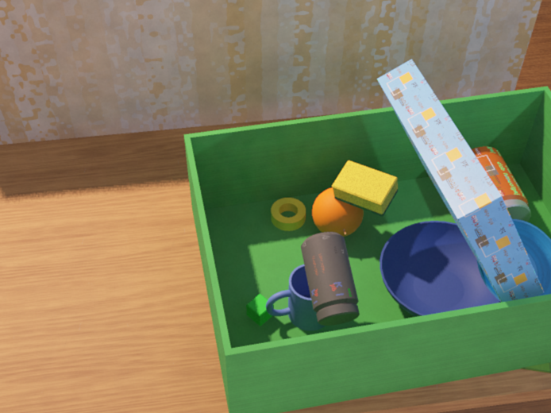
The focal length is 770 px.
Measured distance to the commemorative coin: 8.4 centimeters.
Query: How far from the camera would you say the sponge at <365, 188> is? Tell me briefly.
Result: The sponge at <365, 188> sits 116.7 centimeters from the camera.
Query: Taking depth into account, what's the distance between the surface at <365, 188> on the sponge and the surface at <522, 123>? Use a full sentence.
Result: The straight-line distance between the surface at <365, 188> on the sponge and the surface at <522, 123> is 33.3 centimeters.
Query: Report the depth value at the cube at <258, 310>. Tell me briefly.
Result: The cube at <258, 310> sits 112.7 centimeters from the camera.
